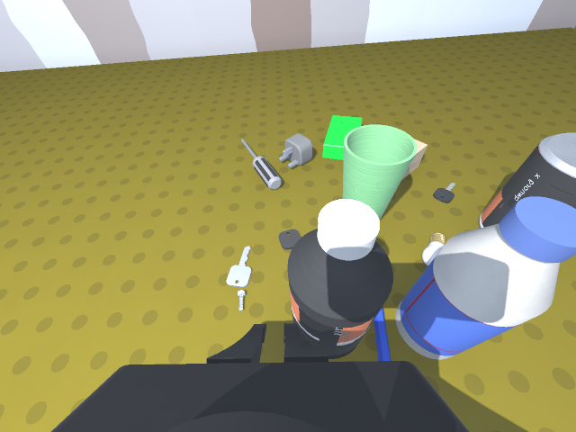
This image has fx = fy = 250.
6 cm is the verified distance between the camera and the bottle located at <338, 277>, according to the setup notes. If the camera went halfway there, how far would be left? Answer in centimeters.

3 cm

